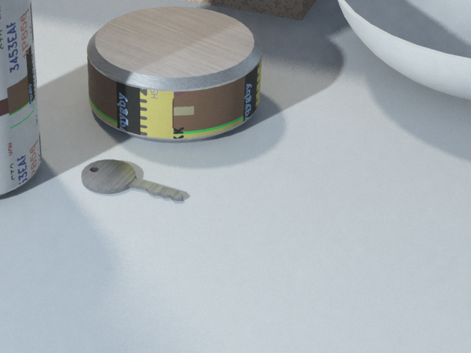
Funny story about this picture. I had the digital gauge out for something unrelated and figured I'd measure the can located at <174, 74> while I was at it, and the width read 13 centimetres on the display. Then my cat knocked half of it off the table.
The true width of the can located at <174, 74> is 13 centimetres.
